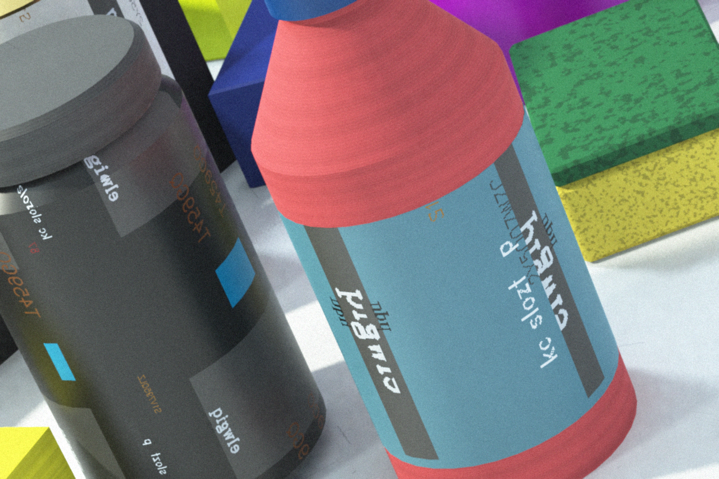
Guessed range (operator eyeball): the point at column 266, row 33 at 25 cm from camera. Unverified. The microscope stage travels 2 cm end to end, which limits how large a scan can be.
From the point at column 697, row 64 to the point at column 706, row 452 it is 14 cm.
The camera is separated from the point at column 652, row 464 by 65 cm.
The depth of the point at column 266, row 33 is 87 cm.
